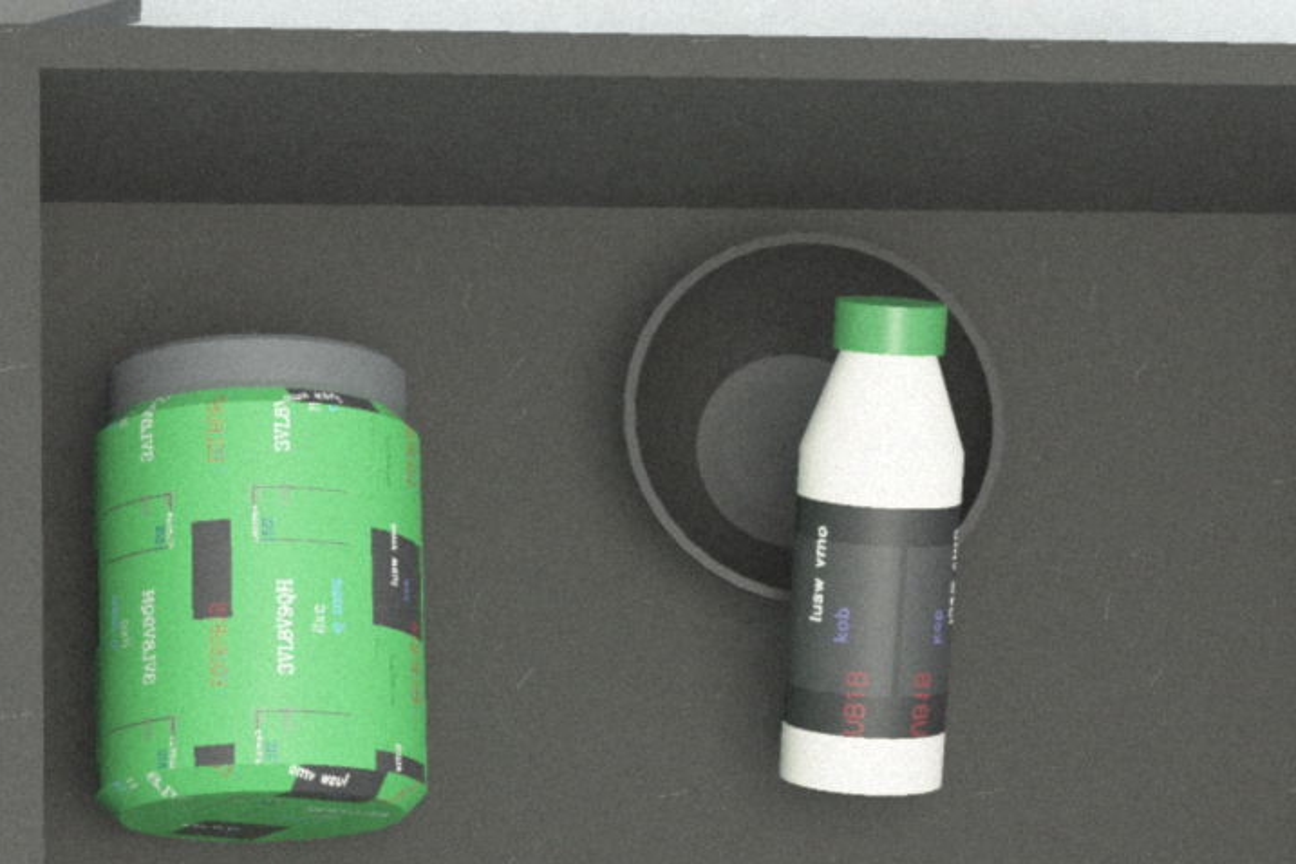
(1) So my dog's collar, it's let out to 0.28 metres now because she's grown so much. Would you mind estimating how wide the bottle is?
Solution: 0.04 metres.
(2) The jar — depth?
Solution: 1.31 metres.
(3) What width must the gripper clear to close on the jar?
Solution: 0.09 metres.
